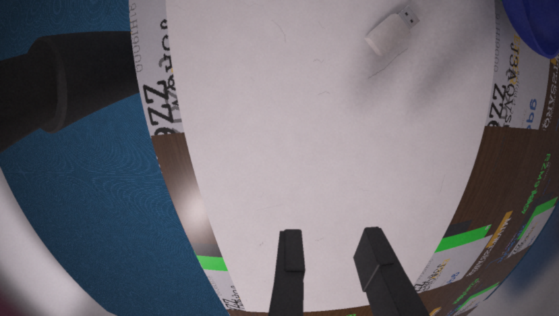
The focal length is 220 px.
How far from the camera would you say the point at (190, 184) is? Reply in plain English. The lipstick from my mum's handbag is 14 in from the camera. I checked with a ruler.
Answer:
I'd say 6.5 in.
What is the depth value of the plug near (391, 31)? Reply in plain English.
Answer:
Roughly 3.9 in from the viewpoint.
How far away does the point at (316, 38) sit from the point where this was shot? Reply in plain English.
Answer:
About 4.5 in.
